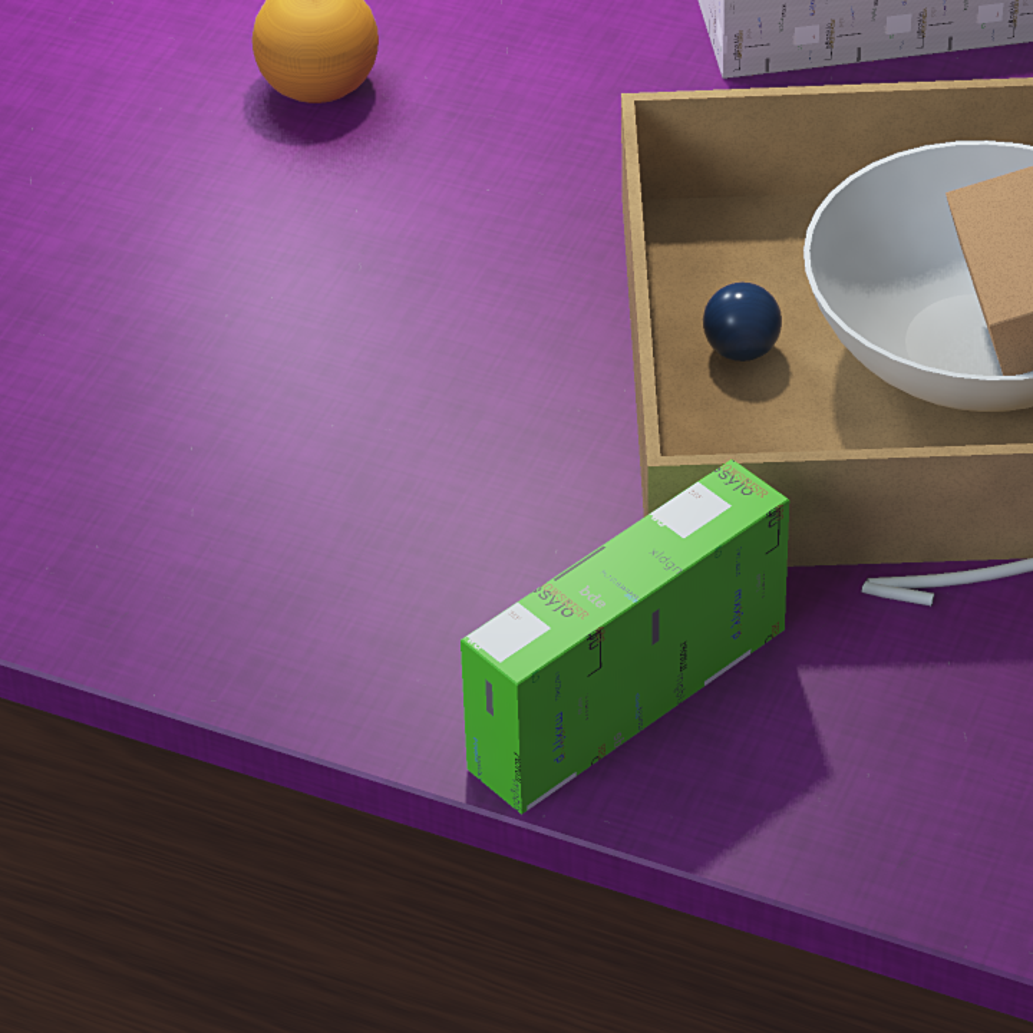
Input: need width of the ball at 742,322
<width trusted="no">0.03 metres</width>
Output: I'd put it at 0.04 metres.
